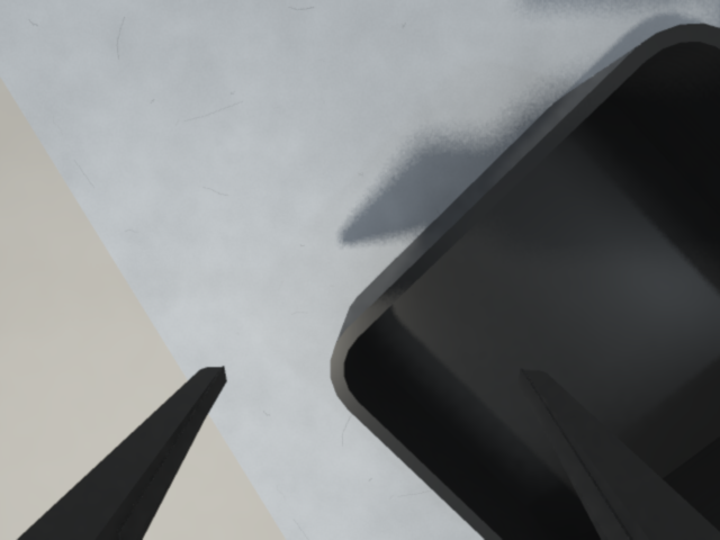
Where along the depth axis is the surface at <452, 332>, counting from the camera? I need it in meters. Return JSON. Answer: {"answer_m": 0.181}
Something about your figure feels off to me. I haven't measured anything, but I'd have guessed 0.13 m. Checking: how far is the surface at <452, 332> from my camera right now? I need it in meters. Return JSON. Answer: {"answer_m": 0.181}
